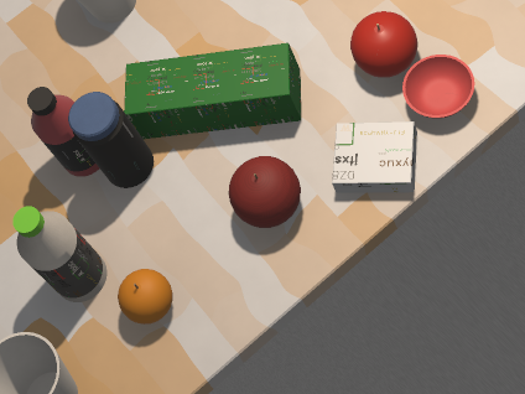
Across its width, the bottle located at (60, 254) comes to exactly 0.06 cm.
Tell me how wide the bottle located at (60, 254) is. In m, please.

About 0.06 metres, going by the photo. Is 0.06 cm a typo?

